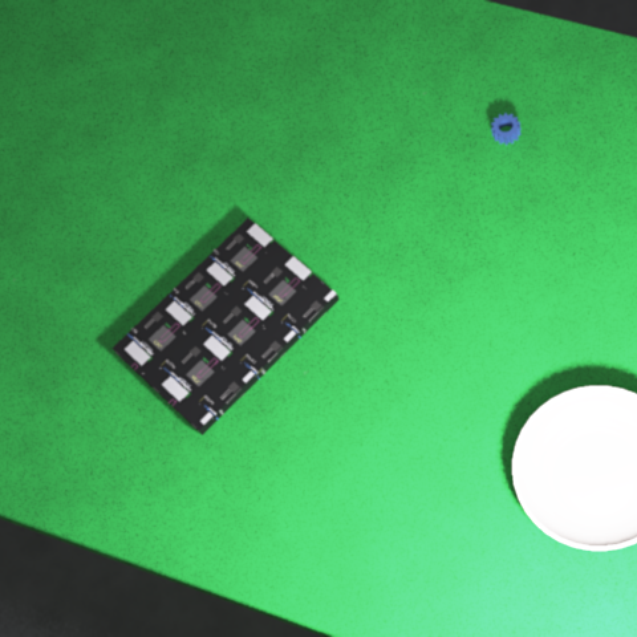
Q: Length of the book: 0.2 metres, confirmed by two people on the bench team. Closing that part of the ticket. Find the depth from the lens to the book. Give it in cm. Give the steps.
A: Physical span ≈ 20.0 cm, as given
Edge pixels: (157, 391), (292, 256)
Span in the image = √((292 − 157)² + (391 − 256)²) = 191 px
Focal length ≈ 1500 px
Depth = focal length × physical span ÷ span in the image = 1500 × 20.0 ÷ 191 = 157.1 cm
